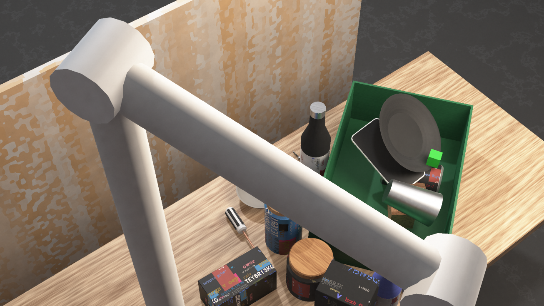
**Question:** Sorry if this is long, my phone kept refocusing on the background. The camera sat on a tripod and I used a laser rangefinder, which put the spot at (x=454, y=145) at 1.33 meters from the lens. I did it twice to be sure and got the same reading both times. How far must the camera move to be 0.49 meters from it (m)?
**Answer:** 0.84 meters.

